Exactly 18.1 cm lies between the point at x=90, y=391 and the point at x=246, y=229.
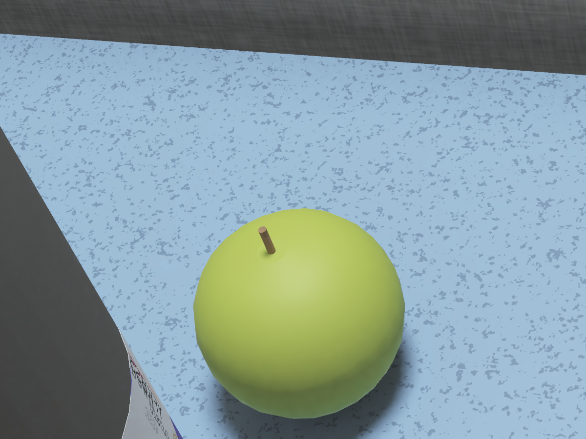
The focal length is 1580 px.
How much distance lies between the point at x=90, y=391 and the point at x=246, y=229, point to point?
Straight line: 18.1 cm.

